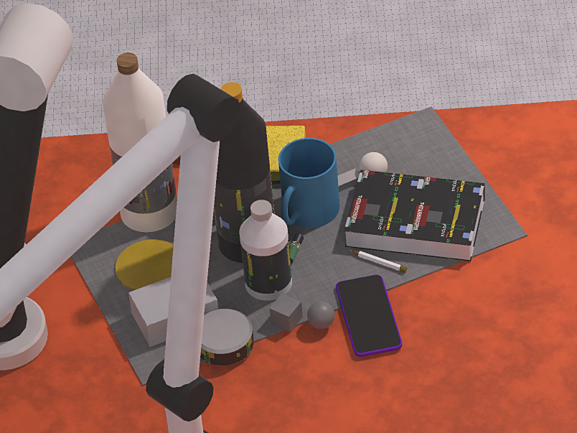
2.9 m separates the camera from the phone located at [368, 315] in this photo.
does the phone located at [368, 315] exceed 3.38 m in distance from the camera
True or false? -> false
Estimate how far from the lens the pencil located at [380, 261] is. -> 2.96 m from the camera.
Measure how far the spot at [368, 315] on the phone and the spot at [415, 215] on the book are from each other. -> 0.15 m
